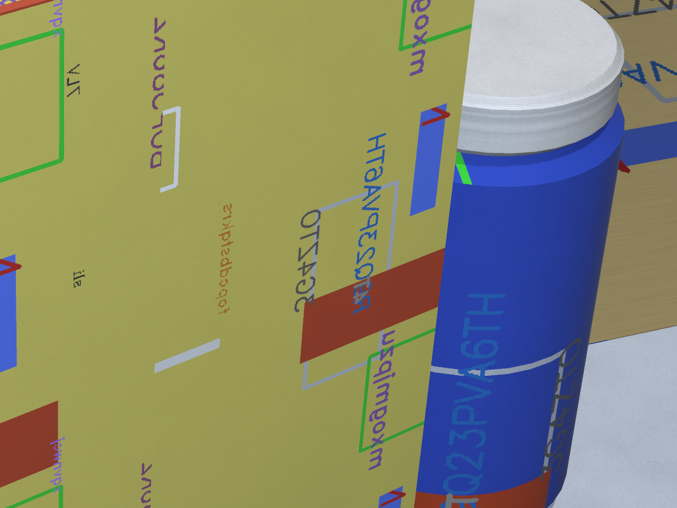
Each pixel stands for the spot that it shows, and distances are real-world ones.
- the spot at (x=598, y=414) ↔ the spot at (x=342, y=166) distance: 210 millimeters
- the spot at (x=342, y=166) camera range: 414 millimeters
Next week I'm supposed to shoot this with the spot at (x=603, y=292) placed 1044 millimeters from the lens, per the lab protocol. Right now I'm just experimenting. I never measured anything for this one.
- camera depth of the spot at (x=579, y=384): 548 millimeters
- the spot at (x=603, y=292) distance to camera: 650 millimeters
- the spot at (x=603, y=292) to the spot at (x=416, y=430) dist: 191 millimeters
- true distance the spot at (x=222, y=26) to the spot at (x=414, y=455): 133 millimeters
